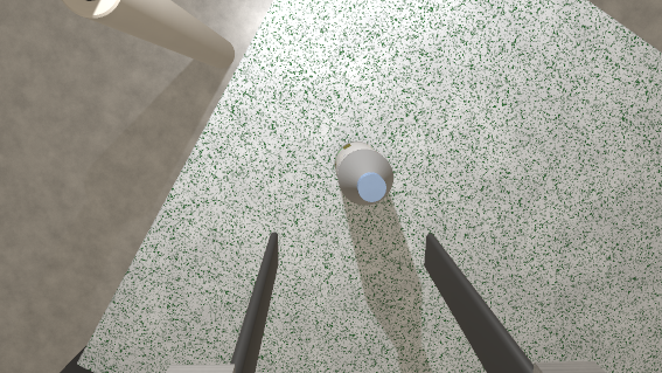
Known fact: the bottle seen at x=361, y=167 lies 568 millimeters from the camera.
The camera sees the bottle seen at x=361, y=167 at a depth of 568 millimeters.
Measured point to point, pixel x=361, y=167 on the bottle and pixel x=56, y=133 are 1575 millimeters apart.
